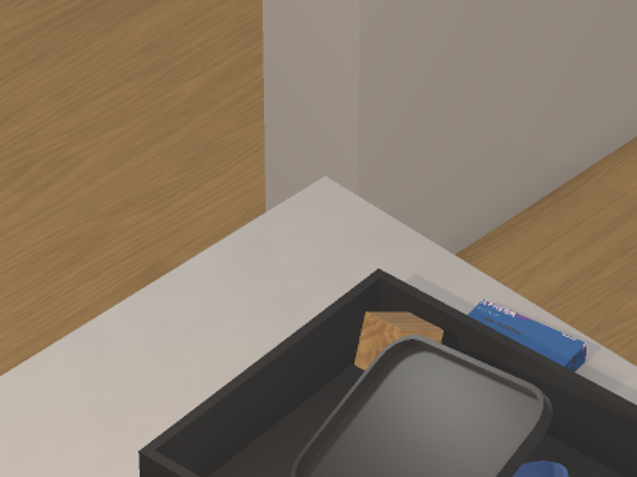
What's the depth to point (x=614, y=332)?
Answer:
~4.46 m
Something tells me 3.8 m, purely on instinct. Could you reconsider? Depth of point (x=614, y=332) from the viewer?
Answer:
~4.46 m
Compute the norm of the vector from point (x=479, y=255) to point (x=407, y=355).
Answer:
~1.67 m
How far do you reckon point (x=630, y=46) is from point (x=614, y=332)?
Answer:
~0.41 m
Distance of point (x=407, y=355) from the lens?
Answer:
~2.92 m
